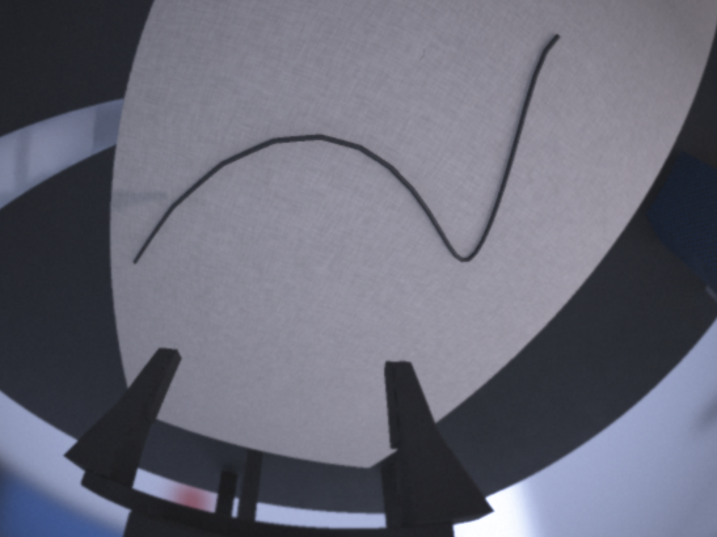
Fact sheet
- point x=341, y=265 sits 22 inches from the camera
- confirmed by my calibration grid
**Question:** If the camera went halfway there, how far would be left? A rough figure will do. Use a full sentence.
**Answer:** That comes to 11 inches.

